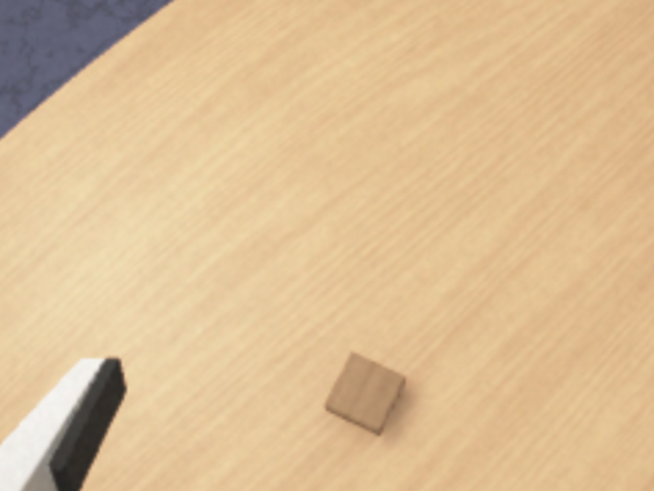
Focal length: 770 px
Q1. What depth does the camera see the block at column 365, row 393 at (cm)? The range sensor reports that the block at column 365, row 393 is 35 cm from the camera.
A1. 35 cm

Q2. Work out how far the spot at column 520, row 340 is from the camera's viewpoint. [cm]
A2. 37 cm

